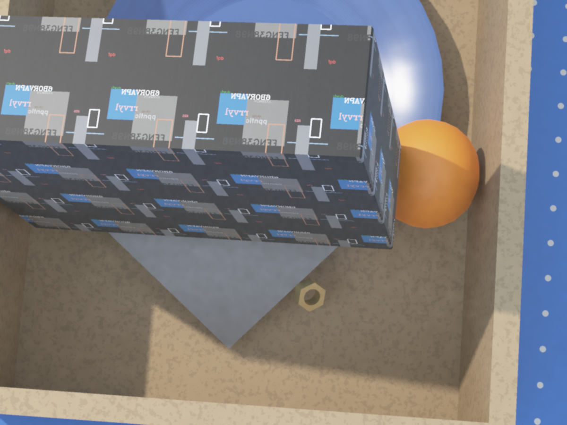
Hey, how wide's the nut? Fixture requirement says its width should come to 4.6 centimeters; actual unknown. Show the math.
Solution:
Distance ≈ 74.7 cm
Opposite edges: (296, 285), (323, 304)
Size in pixels = sqrt((323 - 296)^2 + (304 - 285)^2) = 33 px
Focal length ≈ 1250 px
True size = distance * size in pixels / focal length = 74.7 * 33 / 1250 = 2.0 cm
